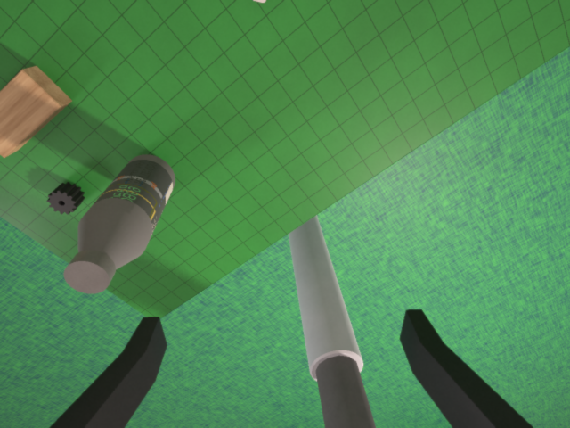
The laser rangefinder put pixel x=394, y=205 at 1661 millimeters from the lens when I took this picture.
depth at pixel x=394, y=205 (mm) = 1661
